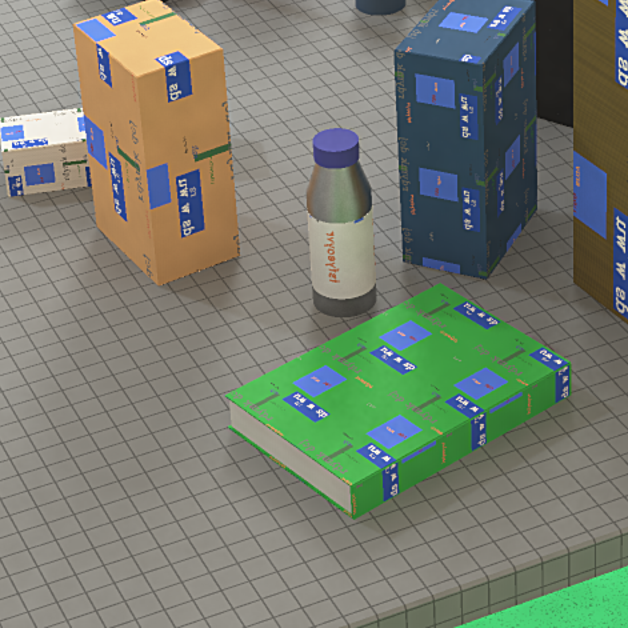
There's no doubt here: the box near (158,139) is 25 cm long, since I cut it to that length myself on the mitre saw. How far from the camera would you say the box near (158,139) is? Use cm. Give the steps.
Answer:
True size ≈ 25.0 cm (given)
Opposite edges: (143, 2), (176, 278)
Size in the image = √((176 - 143)² + (278 - 2)²) = 278 px
Focal length ≈ 2450 px
Depth = focal length · true size / size in the image = 2450 · 25.0 / 278 = 220.3 cm
